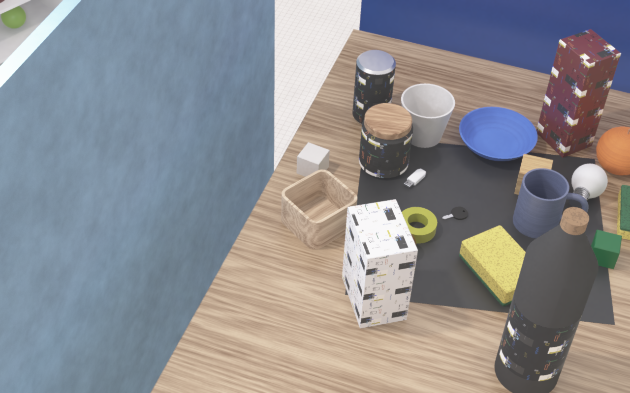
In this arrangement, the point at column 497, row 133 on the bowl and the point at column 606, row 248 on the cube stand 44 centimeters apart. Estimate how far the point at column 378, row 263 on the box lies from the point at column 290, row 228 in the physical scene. 36 centimeters
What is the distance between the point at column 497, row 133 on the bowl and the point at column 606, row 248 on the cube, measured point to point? 44 centimeters
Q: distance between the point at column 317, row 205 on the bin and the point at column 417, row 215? 22 centimeters
